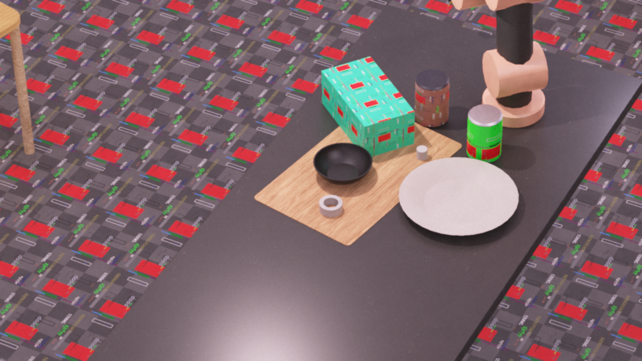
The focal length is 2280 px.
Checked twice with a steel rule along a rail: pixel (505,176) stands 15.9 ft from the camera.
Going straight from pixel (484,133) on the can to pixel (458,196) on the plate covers 0.5 ft.
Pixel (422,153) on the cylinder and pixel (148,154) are 5.1 ft apart.
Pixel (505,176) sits 15.9 ft from the camera.
